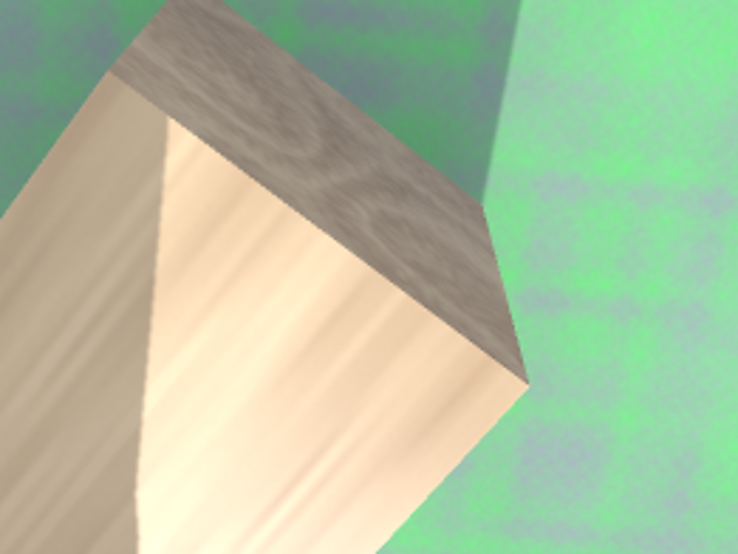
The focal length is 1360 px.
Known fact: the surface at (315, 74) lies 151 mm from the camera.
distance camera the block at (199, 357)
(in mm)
109 mm.

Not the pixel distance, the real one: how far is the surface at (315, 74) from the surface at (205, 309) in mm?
50 mm.

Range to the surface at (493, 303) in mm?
123 mm.

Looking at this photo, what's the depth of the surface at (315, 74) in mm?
151 mm.

